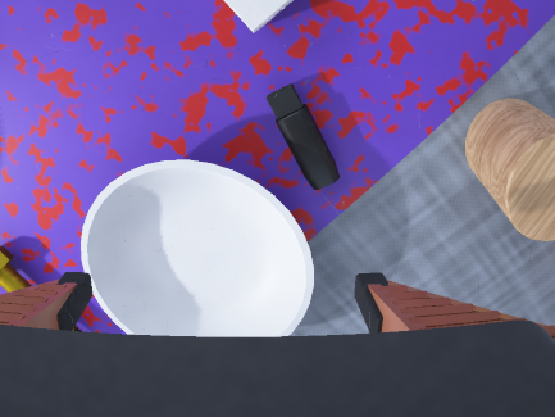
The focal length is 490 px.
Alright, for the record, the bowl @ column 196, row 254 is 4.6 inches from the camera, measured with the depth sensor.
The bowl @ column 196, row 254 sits 4.6 inches from the camera.
